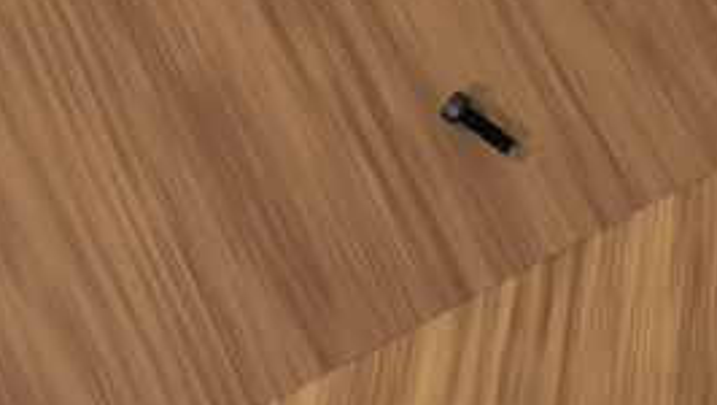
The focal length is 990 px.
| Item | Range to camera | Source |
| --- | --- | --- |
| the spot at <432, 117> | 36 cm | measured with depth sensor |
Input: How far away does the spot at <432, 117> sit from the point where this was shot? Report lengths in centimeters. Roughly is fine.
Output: 36 cm
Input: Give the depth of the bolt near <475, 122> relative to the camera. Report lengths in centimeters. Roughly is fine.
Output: 35 cm
